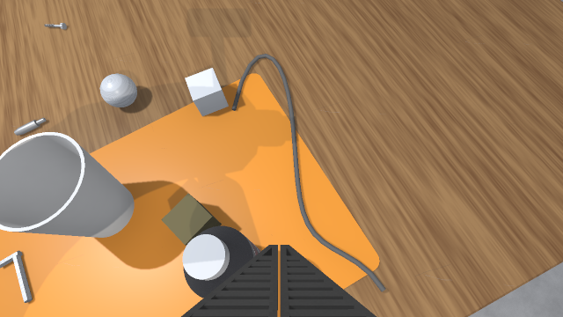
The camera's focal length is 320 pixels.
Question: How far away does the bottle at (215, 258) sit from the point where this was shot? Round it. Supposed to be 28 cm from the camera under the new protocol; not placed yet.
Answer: Approximately 22 cm

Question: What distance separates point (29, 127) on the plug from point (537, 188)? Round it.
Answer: Approximately 61 cm

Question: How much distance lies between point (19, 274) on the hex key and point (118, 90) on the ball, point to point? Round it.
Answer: Approximately 23 cm

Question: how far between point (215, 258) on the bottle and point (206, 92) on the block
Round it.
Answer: Approximately 22 cm

